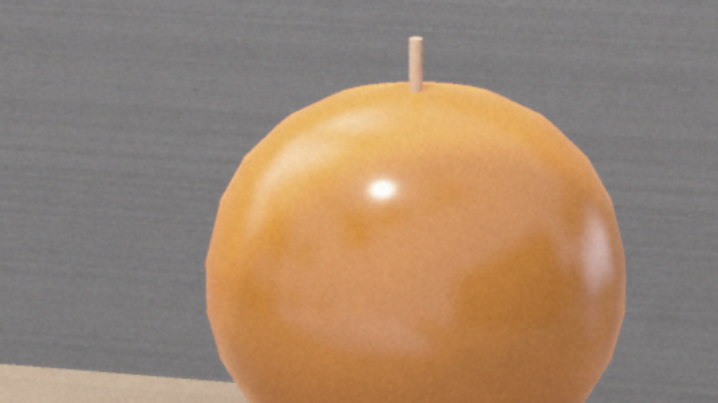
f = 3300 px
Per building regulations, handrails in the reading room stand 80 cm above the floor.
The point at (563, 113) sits 83.4 cm from the camera.
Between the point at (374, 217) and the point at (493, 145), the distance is 2.8 cm.
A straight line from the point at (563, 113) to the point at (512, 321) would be 23.7 cm long.
